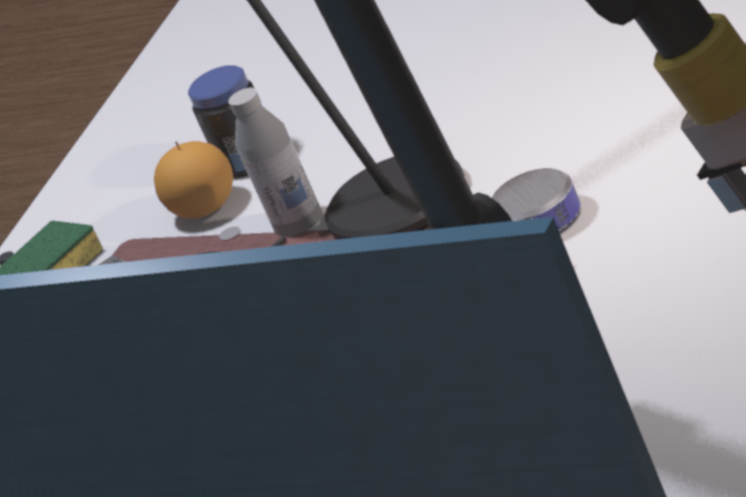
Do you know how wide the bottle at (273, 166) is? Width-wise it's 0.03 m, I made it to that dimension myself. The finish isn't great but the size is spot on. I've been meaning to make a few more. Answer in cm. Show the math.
Physical size ≈ 3.0 cm, as given
No estimate is needed, so the answer is 3.0 cm.
